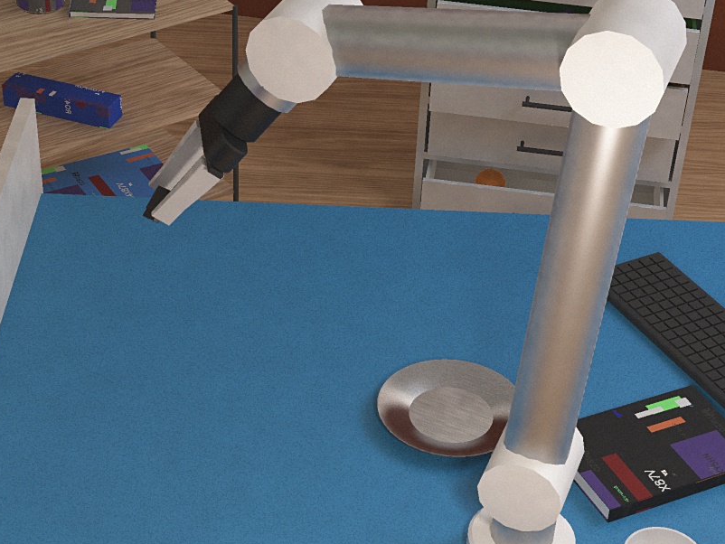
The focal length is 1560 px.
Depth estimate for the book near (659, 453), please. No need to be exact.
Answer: approximately 1.9 m
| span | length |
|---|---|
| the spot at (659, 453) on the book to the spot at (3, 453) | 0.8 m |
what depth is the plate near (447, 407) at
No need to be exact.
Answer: approximately 2 m
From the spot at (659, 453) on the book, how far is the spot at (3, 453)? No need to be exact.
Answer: 0.8 m
